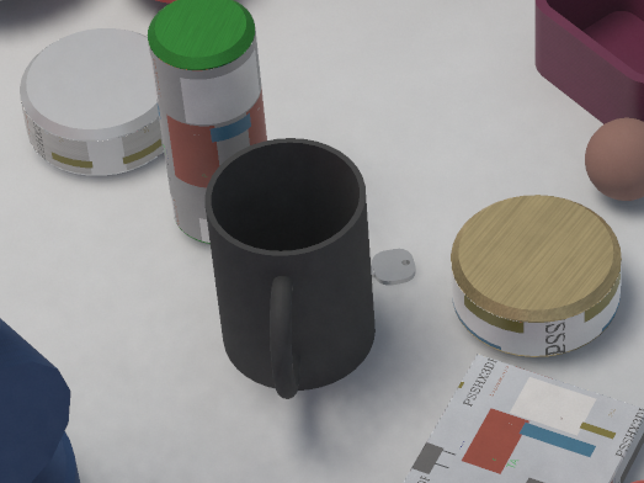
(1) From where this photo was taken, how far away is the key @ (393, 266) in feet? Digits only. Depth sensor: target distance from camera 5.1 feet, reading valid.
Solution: 5.1
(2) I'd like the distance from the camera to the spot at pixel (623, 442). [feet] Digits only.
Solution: 4.7
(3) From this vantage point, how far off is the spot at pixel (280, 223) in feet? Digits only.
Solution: 5
